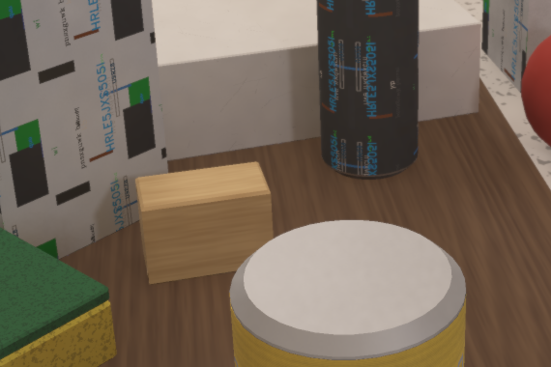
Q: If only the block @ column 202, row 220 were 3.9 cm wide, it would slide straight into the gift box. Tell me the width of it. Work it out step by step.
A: Depth ≈ 53.7 cm
Edges: (141, 231), (270, 214)
Apparent span = √((270 - 141)² + (231 - 214)²) = 130 px
Focal length ≈ 1190 px
Real span = depth × apparent span / focal length = 53.7 × 130 / 1190 = 5.9 cm
